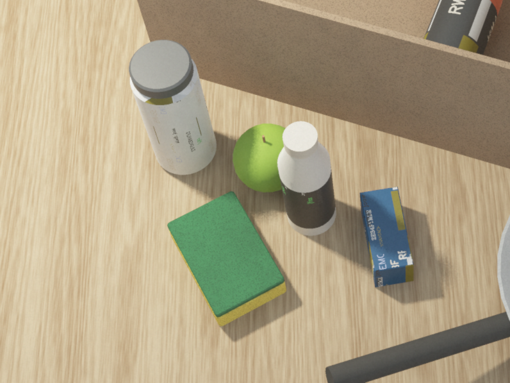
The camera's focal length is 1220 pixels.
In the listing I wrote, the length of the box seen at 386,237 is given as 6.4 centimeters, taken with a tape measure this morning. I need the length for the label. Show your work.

Actual size ≈ 6.4 cm, as given
Answer: 6.4 cm
